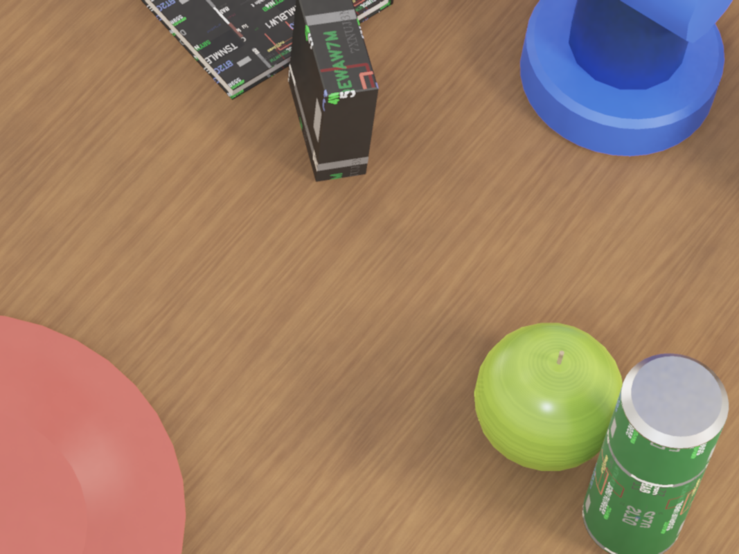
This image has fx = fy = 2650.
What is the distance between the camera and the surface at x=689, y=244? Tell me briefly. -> Looks like 4.9 ft.
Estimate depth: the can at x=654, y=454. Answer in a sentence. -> The can at x=654, y=454 sits about 4.2 ft away.
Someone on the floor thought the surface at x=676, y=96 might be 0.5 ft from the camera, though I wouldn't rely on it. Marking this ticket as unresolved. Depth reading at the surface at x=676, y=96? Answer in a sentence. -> Its depth is about 5 ft.
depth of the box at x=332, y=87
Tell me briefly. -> Around 4.7 ft.
